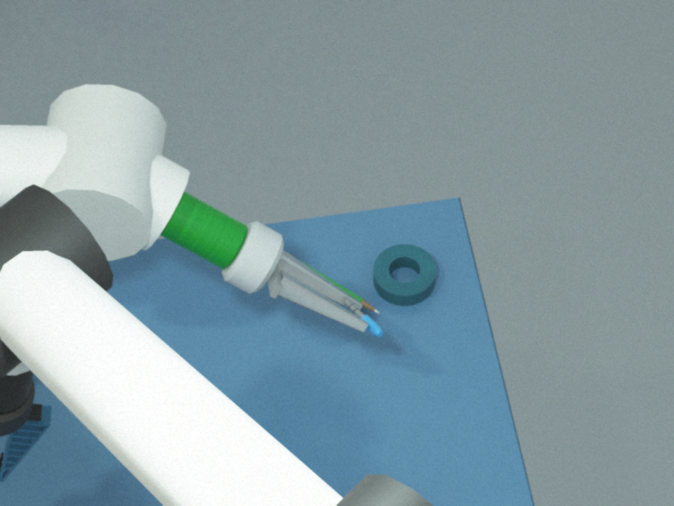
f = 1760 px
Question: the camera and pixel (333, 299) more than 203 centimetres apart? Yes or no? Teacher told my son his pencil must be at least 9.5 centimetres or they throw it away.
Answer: No.

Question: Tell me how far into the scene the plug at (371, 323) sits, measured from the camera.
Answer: About 165 centimetres from the camera.

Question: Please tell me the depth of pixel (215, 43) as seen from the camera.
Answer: I'd estimate 322 centimetres.

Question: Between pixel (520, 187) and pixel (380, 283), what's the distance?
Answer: I'd say 125 centimetres.

